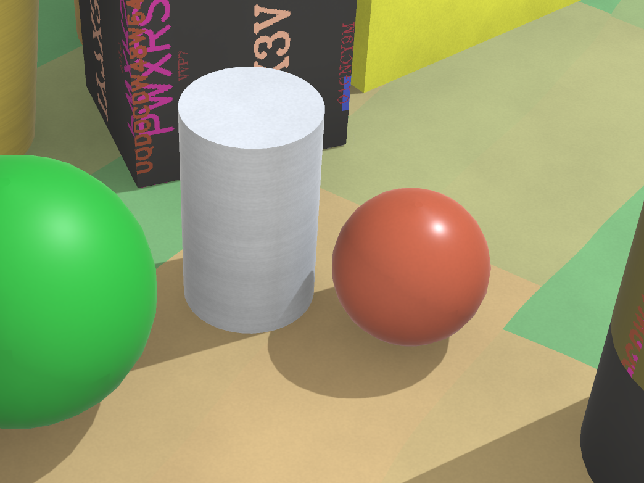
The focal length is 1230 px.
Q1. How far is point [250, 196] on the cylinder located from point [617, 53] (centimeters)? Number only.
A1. 21.1

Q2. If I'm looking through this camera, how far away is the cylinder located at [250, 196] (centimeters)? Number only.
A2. 31

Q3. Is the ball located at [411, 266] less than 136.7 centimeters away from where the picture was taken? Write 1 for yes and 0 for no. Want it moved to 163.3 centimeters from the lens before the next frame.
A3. 1

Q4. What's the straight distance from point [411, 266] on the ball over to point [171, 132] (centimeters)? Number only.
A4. 10.4

